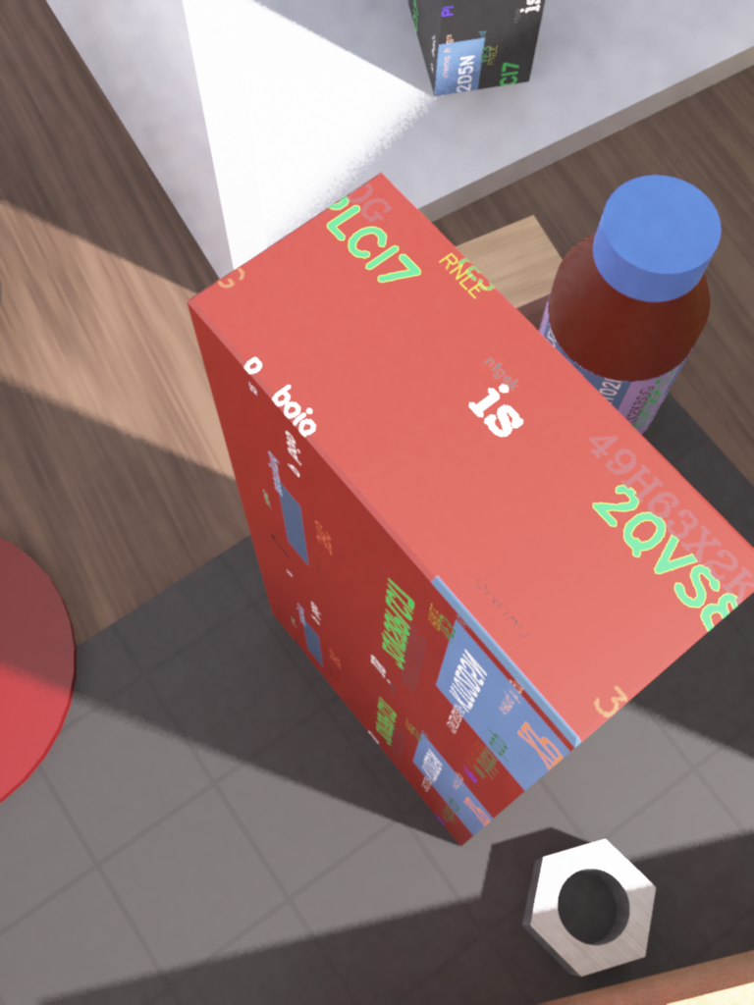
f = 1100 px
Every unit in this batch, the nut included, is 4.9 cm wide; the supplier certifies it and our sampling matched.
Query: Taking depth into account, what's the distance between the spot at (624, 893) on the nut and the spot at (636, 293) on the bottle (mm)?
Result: 214 mm
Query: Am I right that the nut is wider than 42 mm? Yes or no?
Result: Yes
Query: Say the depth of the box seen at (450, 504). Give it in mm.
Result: 213 mm
